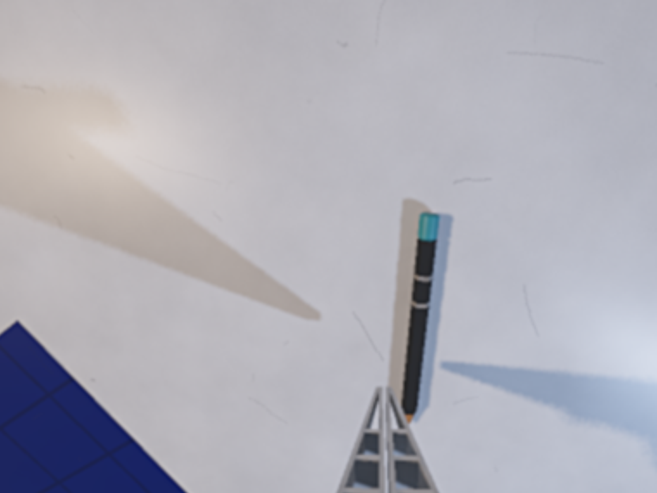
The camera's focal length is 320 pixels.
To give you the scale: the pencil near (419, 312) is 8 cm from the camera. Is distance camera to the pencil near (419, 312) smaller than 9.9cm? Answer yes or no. Yes
